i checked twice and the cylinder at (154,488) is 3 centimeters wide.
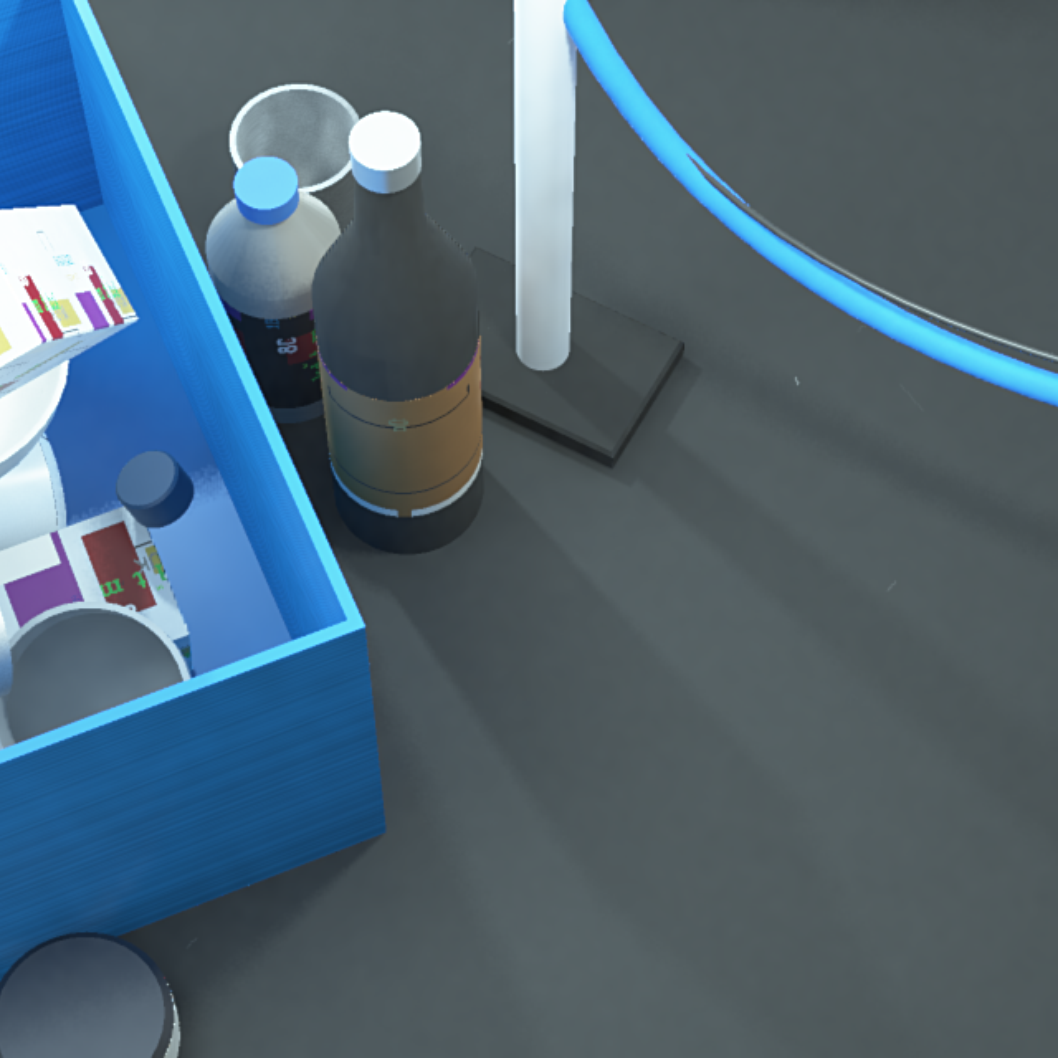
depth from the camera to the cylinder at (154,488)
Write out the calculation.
Actual span ≈ 3.0 cm, as given
Edges: (128, 510), (180, 468)
Span in the image = √((180 - 128)² + (510 - 468)²) = 67 px
Focal length ≈ 3070 px
Depth = focal length · actual span / span in the image = 3070 · 3.0 / 67 = 137.5 cm
